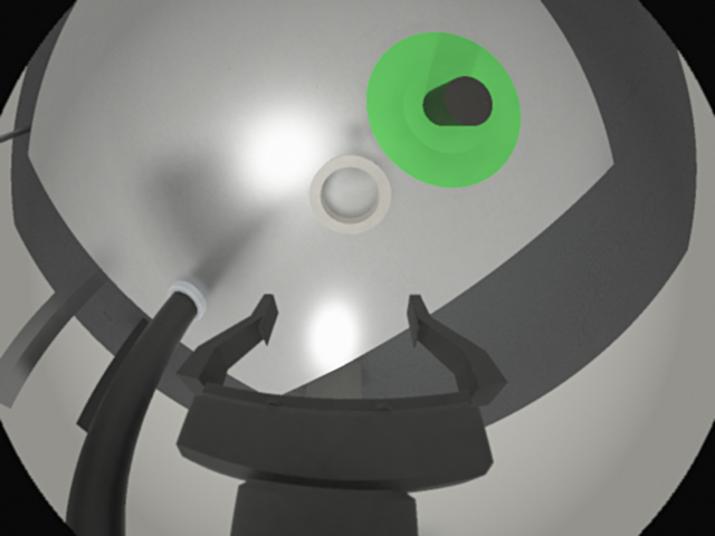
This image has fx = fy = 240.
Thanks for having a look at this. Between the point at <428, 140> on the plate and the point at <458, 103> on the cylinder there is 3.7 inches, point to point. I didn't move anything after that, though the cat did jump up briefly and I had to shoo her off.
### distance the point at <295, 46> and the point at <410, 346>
Roughly 75.5 inches.

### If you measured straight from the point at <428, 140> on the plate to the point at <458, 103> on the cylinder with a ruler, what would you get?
3.7 inches.

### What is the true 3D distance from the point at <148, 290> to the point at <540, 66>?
Roughly 33.9 inches.

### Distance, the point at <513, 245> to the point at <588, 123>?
Roughly 11.2 inches.

